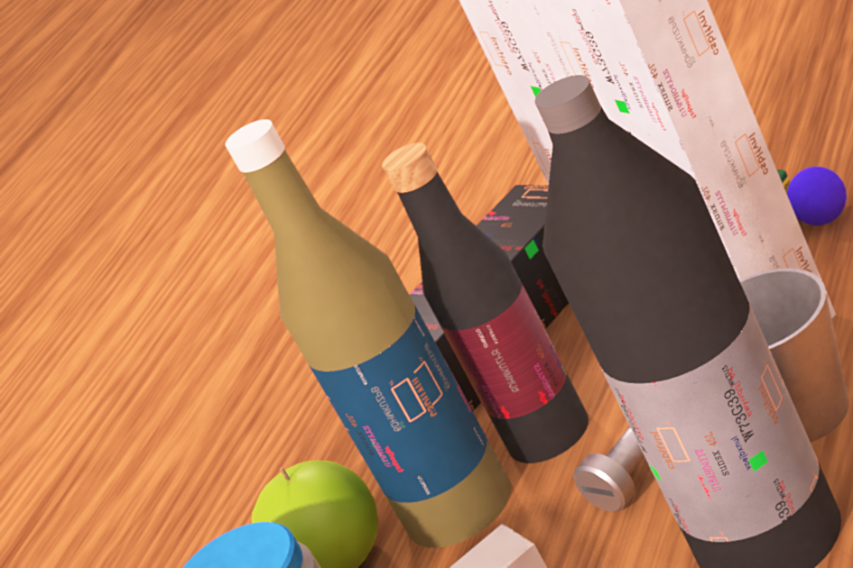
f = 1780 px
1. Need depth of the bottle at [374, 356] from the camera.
About 108.3 cm.
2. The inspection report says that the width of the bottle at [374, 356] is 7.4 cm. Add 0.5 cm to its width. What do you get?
It works out to 7.9 cm.
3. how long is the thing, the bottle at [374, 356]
It's 30.5 cm long.
